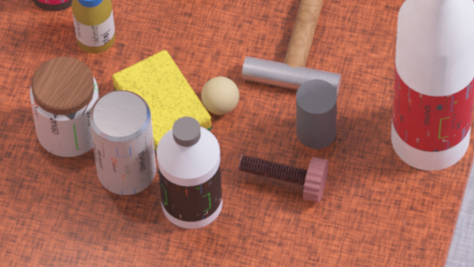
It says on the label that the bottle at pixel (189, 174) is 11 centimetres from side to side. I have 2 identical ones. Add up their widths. 22 centimetres
